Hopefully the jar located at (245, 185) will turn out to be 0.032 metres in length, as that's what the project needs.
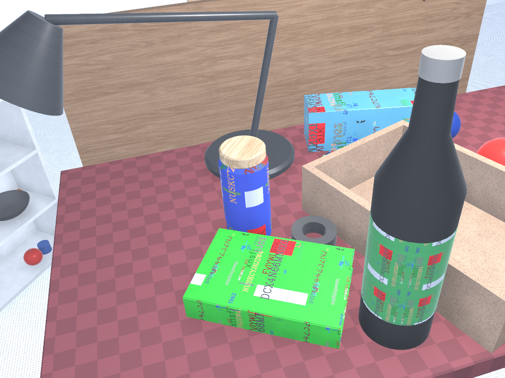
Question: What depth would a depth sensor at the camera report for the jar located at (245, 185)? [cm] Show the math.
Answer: Real size: about 12.3 cm
Edge pixels: (242, 135), (246, 232)
Size in the image = sqrt((246 - 242)^2 + (232 - 135)^2) = 97 px
Focal length: about 470 px
Depth = focal length * real size / size in the image = 470 * 12.3 / 97 = 59.6 cm
